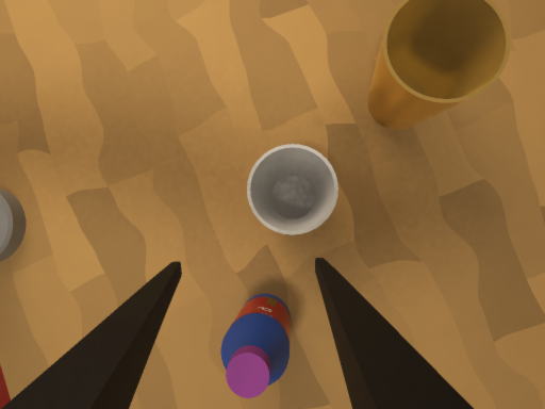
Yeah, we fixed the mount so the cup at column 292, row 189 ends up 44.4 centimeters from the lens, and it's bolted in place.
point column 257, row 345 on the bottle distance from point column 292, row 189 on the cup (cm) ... 21.7
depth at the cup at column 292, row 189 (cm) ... 44.4
